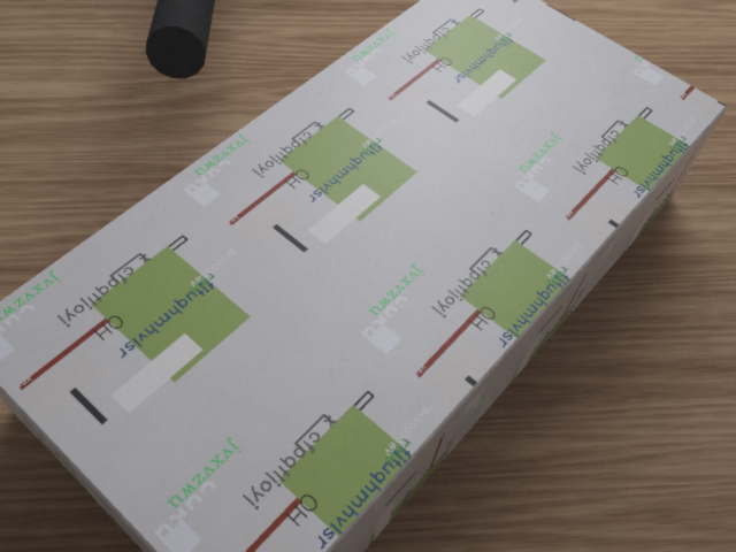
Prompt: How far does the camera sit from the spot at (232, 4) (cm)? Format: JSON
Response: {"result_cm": 40.2}

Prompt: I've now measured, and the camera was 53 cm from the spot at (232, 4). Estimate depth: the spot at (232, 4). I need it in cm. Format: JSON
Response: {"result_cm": 53}

